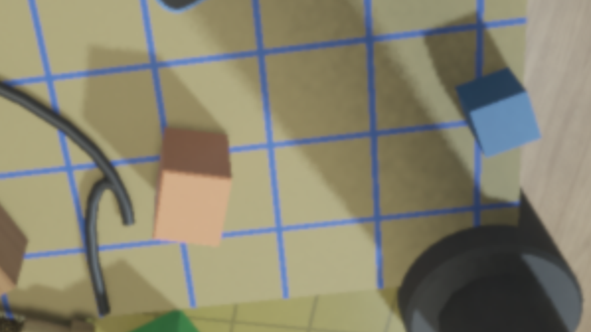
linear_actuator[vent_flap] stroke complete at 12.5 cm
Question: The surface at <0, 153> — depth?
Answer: 42.1 cm

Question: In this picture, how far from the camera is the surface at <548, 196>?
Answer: 160.8 cm

